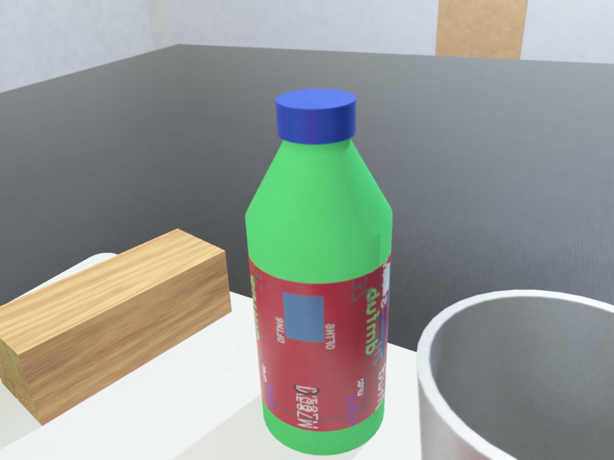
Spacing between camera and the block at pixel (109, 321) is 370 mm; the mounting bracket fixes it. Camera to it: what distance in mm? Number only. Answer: 370
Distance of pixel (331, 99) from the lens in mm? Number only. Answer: 267
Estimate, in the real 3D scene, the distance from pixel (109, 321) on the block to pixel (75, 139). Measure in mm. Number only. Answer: 602
